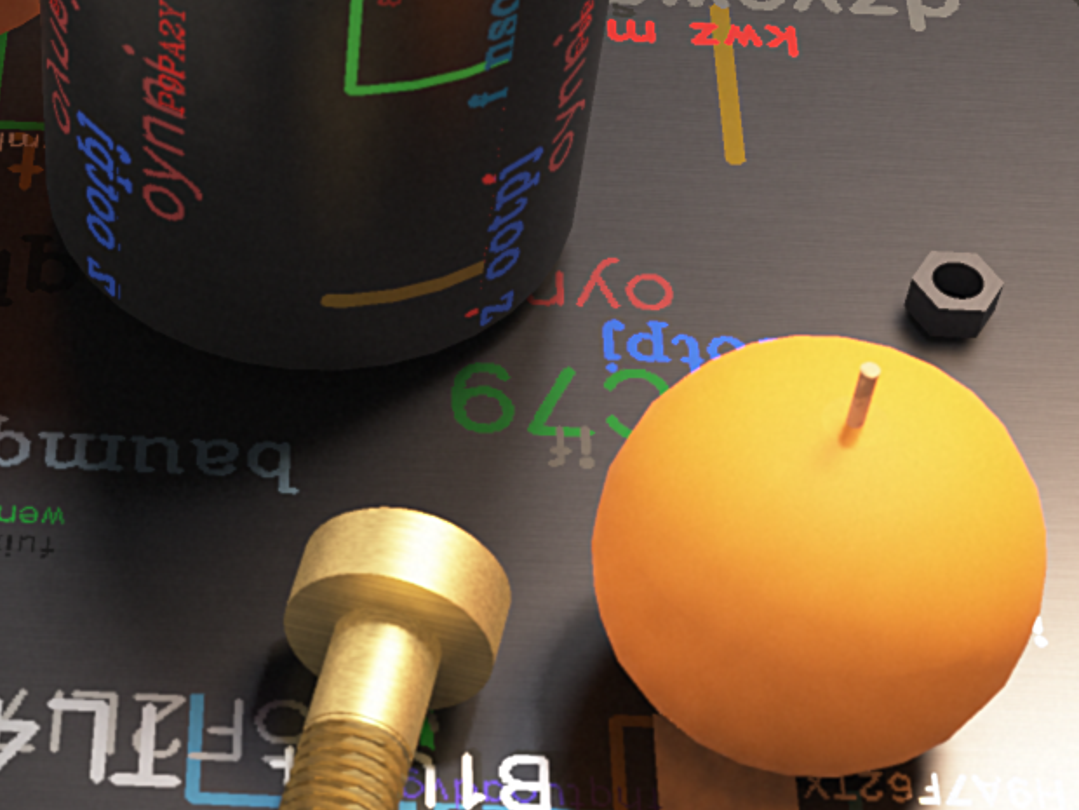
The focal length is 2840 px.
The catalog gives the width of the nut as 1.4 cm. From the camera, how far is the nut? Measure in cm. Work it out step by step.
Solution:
True span ≈ 1.4 cm (given)
Edges: (917, 270), (988, 318)
Span in the image = √((988 - 917)² + (318 - 270)²) = 86 px
Depth = focal length × true span / span in the image = 2840 × 1.4 / 86 = 46.2 cm
